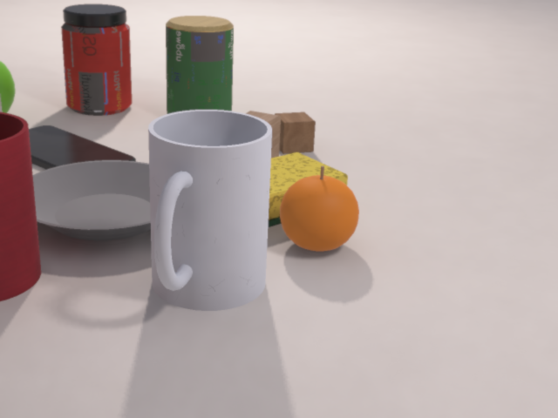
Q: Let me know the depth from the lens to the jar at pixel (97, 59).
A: It's about 85 centimeters away.
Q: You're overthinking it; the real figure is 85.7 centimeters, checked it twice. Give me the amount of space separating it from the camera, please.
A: 85.7 centimeters from the camera.
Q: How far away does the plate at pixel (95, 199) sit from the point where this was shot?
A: The depth is 65.9 centimeters.
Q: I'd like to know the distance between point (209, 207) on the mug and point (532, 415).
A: 22.2 centimeters
